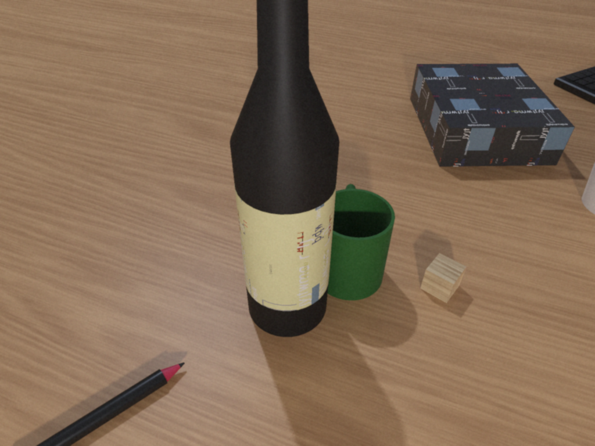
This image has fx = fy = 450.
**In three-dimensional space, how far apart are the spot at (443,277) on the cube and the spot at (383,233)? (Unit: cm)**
8.4 centimetres

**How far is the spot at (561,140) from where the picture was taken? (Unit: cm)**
58.4 centimetres

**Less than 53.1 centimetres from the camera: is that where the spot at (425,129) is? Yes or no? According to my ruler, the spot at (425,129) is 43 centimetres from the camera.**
Yes

